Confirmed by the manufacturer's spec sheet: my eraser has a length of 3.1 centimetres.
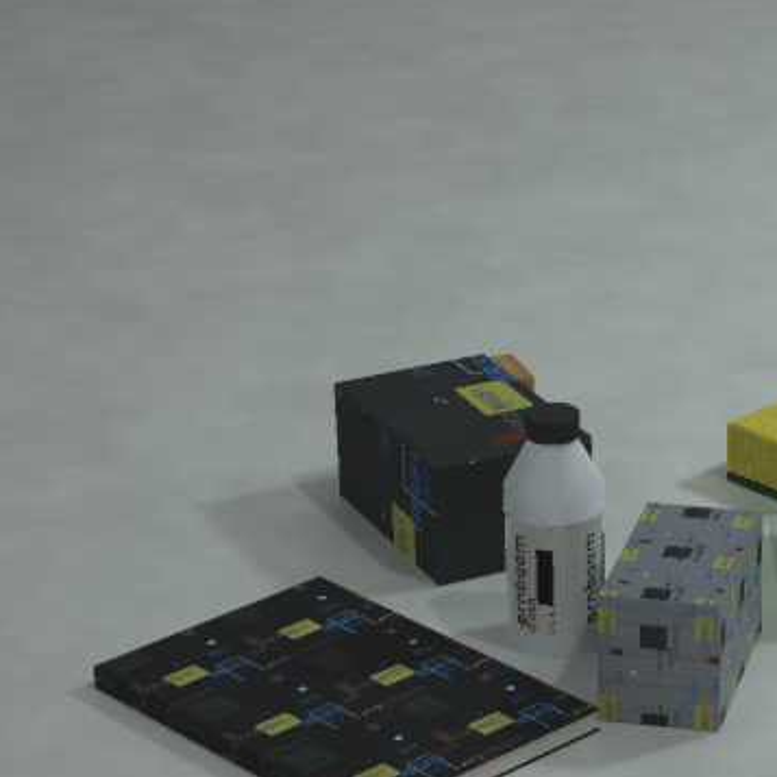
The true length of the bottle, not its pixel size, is 14 centimetres.
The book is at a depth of 171 centimetres.
